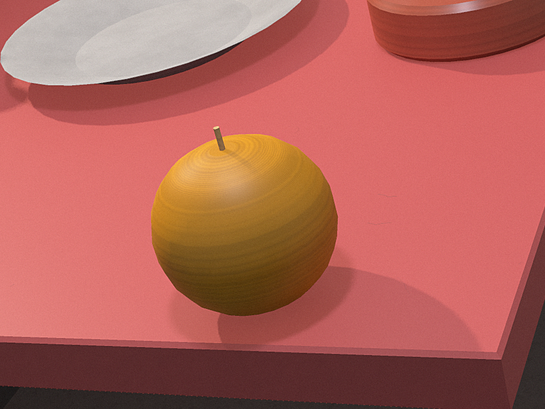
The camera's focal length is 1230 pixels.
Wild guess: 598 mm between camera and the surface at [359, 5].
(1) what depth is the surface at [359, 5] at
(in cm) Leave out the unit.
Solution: 82
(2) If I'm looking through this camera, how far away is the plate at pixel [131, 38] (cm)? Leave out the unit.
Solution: 86
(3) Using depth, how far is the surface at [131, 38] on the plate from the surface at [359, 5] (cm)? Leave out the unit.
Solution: 16.2
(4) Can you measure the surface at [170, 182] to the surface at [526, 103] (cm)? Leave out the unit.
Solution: 22.3
